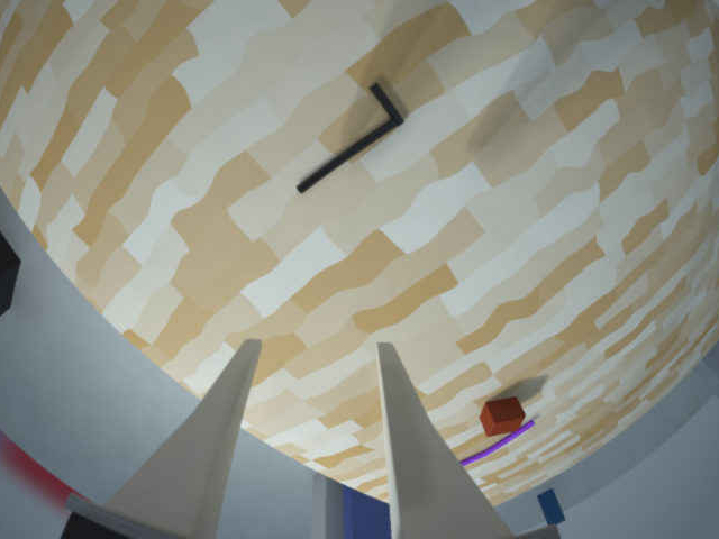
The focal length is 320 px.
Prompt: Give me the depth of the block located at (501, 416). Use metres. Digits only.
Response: 0.22

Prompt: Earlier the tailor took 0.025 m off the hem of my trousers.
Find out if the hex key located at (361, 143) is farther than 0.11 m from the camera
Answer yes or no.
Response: Yes.

